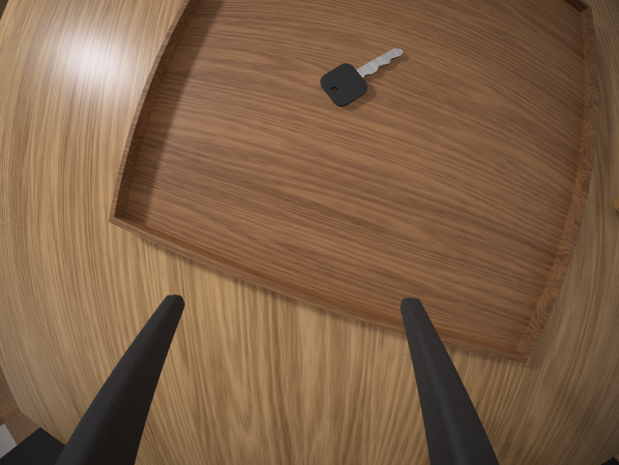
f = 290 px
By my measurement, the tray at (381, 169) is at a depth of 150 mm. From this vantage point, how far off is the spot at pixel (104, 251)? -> About 180 mm
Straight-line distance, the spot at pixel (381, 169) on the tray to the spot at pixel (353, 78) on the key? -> About 53 mm
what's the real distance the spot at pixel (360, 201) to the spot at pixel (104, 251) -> About 187 mm
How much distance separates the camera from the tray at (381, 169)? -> 150 mm
